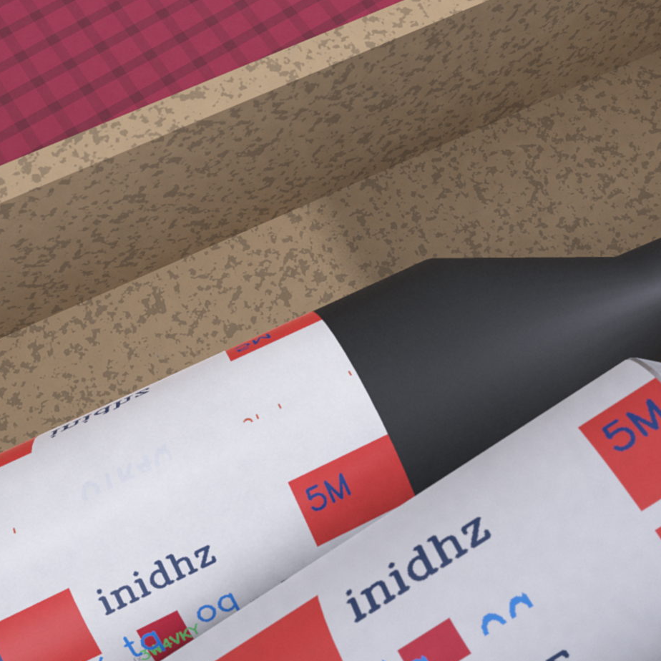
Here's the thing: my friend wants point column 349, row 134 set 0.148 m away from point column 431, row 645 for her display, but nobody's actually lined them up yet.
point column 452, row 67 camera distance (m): 0.273
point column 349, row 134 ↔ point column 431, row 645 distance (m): 0.172
